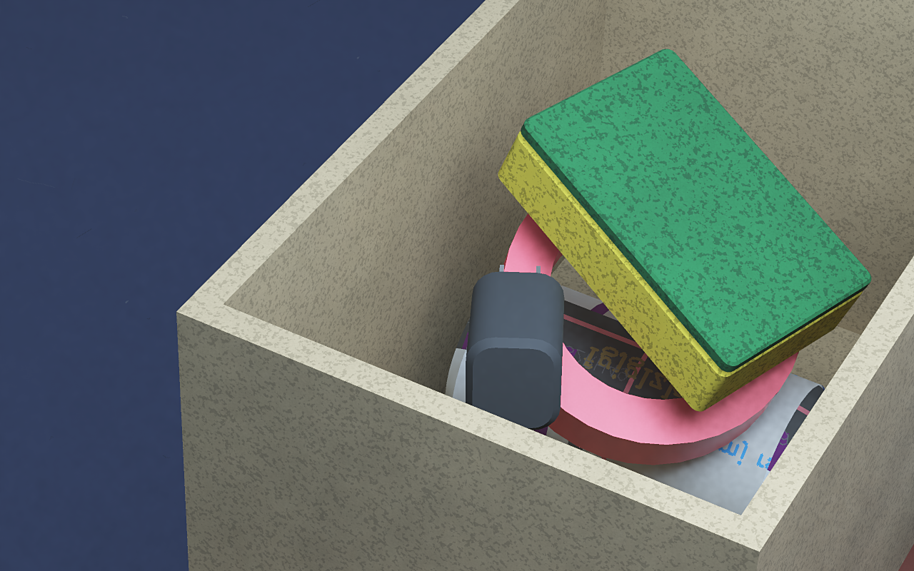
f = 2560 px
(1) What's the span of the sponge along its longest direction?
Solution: 4.6 in
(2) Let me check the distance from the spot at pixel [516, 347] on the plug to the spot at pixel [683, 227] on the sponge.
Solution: 3.1 in
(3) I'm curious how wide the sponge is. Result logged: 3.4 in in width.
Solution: 3.4 in
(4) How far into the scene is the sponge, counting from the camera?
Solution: 37.3 in
